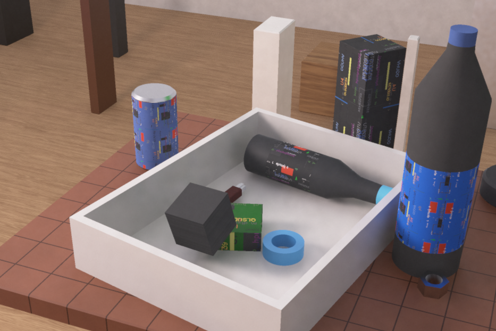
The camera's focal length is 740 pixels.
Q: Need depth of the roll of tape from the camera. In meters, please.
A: 0.931
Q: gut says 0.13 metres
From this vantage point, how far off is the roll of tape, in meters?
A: 0.931
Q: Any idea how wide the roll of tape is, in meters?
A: 0.052
